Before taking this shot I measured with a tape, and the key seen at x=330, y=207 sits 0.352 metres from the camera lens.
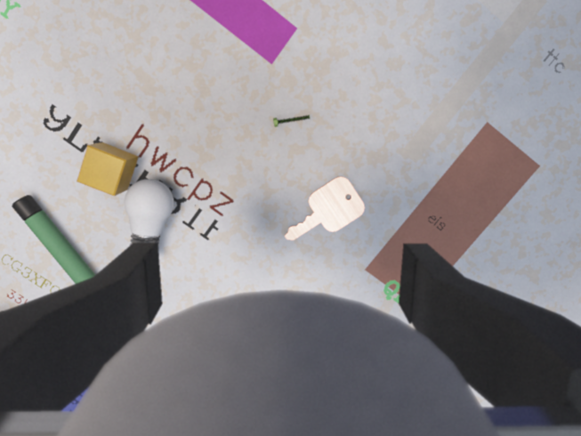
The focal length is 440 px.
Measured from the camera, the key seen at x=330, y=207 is 0.352 metres away.
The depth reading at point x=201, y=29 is 0.324 metres.
